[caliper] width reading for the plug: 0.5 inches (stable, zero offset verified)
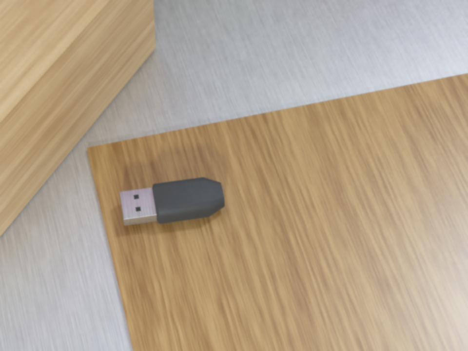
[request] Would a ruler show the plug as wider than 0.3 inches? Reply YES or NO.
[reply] YES
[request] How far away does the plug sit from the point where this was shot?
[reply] 12 inches
